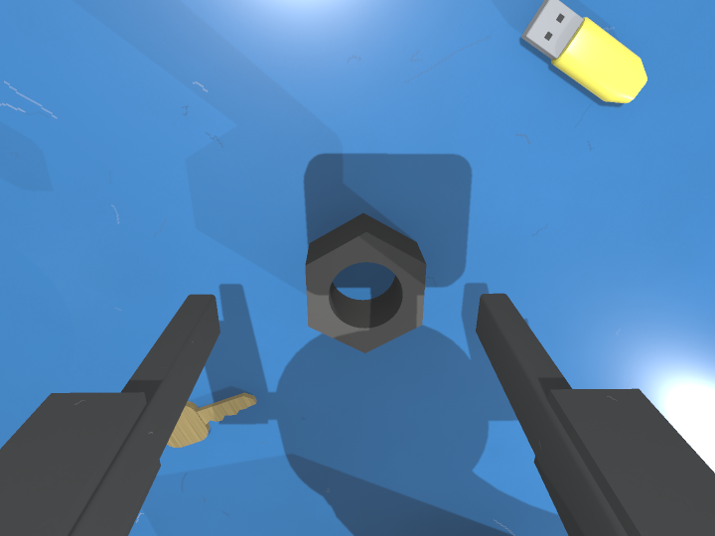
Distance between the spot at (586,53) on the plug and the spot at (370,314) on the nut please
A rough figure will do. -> 10 cm
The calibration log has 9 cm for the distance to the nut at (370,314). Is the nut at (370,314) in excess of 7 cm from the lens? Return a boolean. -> True
